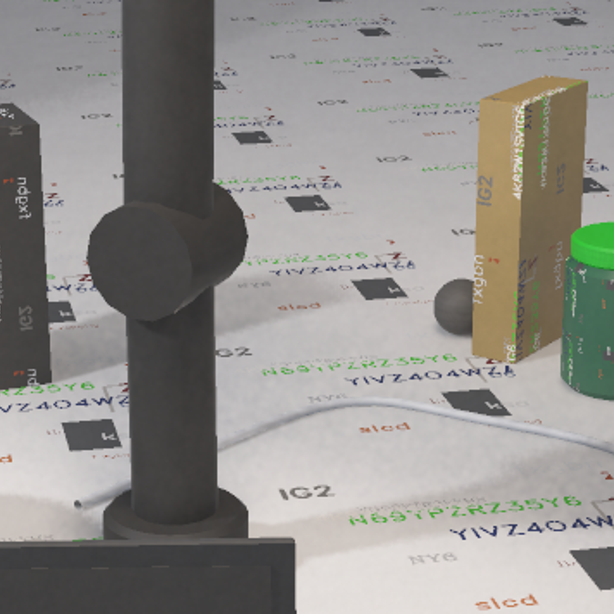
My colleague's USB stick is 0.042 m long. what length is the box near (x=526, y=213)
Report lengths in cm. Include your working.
Depth ≈ 148.2 cm
Endpoints: (520, 360), (534, 79)
Span in the image = √((534 - 520)² + (360 - 79)²) = 281 px
Focal length ≈ 2050 px
Physical span = depth · span in the image / focal length = 148.2 · 281 / 2050 = 20.3 cm
